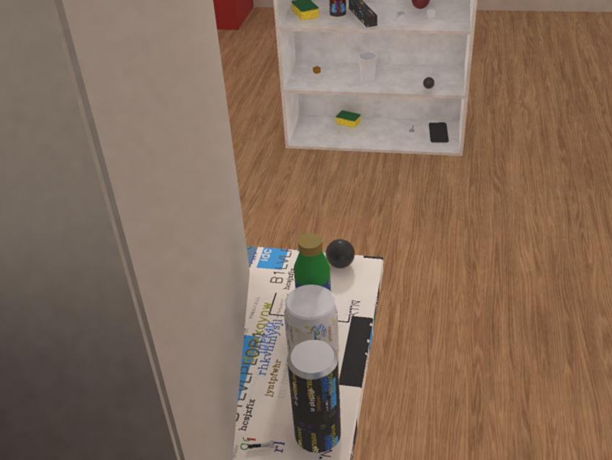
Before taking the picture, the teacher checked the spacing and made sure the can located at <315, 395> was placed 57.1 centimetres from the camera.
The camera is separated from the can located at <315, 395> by 57.1 centimetres.
